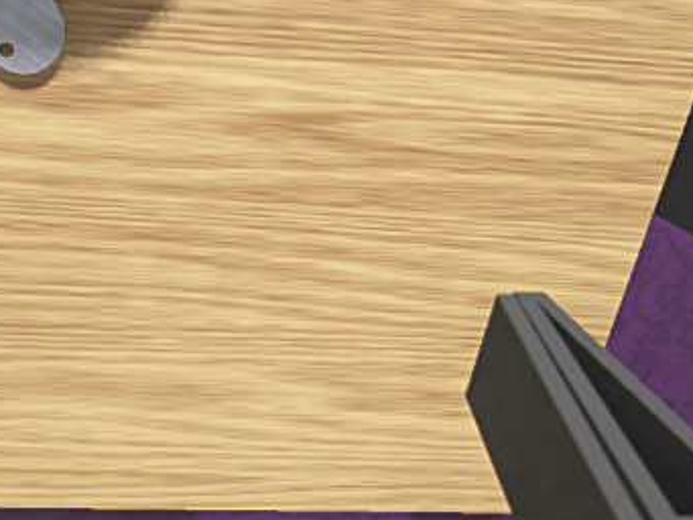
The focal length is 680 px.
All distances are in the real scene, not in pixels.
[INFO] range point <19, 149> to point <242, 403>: 4 inches
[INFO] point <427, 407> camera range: 10 inches
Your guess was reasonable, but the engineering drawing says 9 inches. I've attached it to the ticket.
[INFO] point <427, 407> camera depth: 9 inches
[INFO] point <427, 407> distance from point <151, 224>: 4 inches
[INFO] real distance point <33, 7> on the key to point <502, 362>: 5 inches
